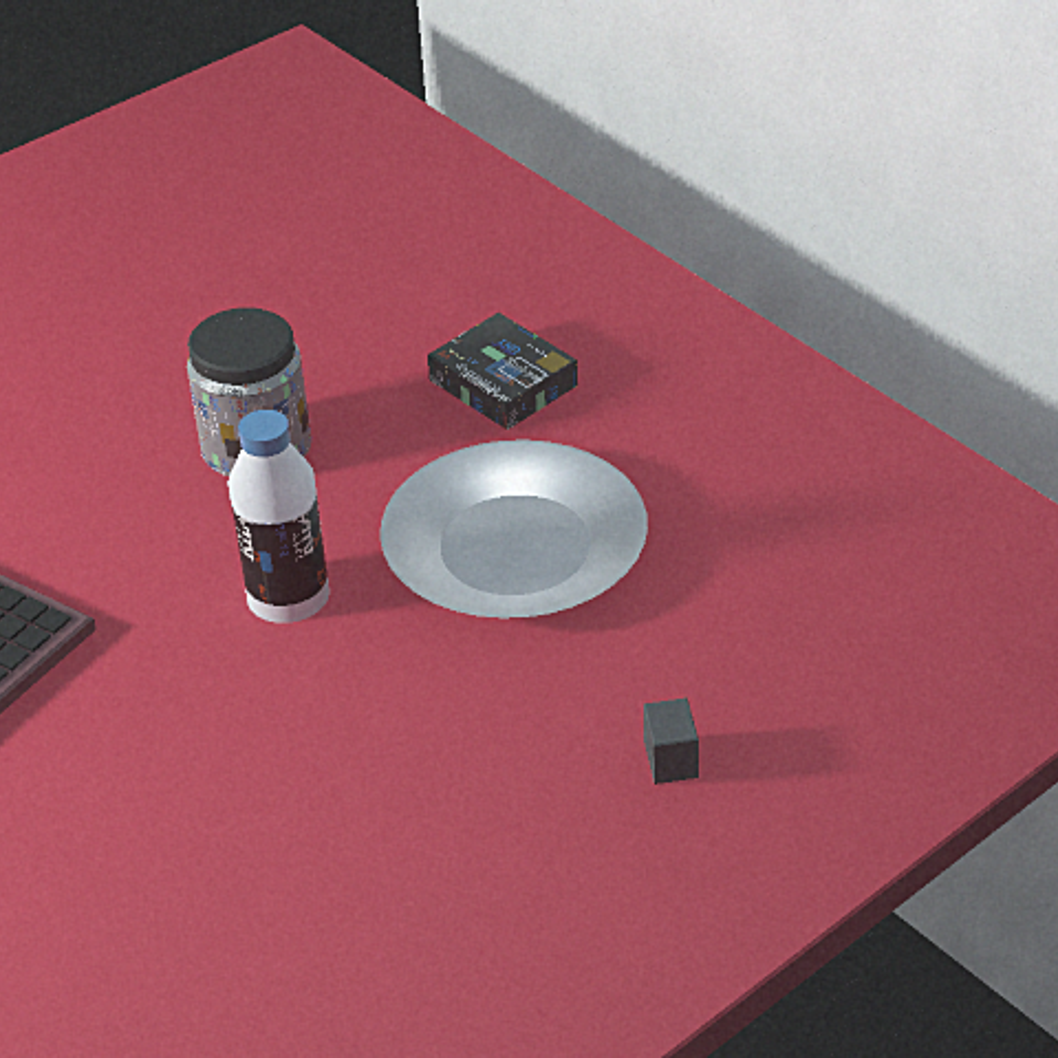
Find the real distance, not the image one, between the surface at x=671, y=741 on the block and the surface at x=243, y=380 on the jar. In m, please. Approximately 0.4m
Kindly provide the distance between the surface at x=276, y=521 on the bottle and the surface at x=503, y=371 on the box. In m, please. Approximately 0.27m
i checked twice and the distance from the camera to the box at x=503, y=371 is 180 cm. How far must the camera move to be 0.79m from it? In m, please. 1.01m
